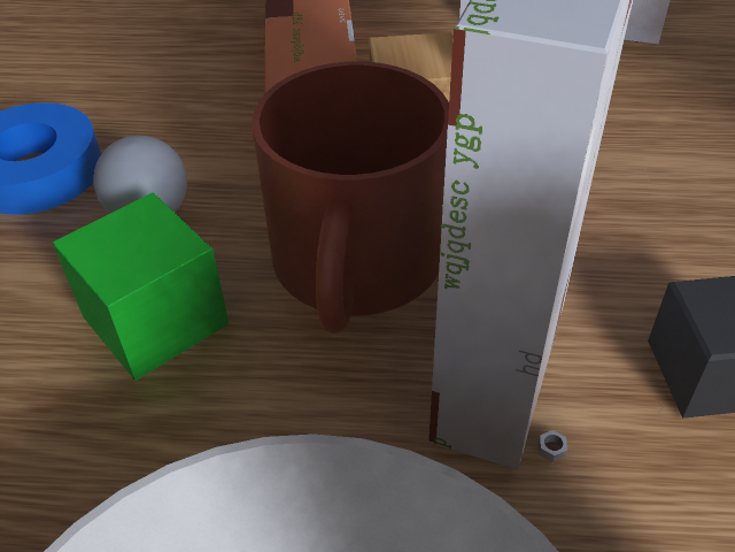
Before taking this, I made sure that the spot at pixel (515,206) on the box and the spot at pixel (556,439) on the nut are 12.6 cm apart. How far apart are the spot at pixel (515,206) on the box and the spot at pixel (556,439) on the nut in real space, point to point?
The stated value is 12.6 cm.
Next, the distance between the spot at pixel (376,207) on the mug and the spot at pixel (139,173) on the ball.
I get 12.1 cm.
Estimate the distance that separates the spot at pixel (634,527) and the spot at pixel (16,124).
It comes to 35 cm.
